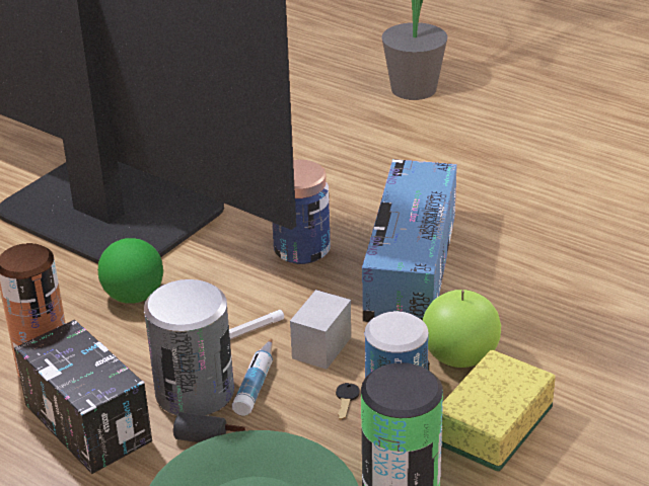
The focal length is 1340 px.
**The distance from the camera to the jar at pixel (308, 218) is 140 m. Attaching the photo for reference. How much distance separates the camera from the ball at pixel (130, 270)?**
133 cm.

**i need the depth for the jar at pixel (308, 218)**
I think there's been a mix-up: it looks like 138.2 cm, not 140 m.

